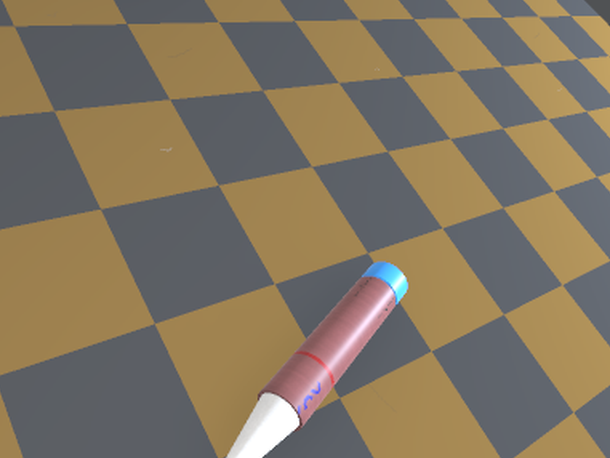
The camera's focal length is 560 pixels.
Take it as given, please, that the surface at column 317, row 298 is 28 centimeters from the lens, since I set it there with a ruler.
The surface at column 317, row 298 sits 28 centimeters from the camera.
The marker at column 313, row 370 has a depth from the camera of 22.9 centimeters.
